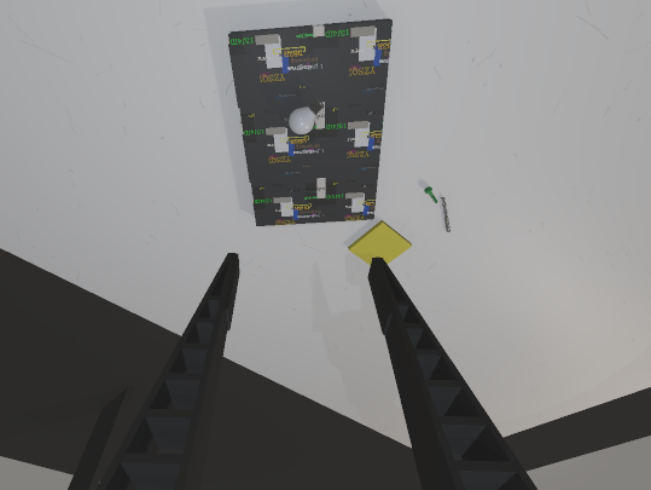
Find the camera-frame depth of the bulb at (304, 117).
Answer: 329 mm
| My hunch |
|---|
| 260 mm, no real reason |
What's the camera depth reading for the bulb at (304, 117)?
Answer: 329 mm
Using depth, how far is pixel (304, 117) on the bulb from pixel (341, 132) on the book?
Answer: 54 mm
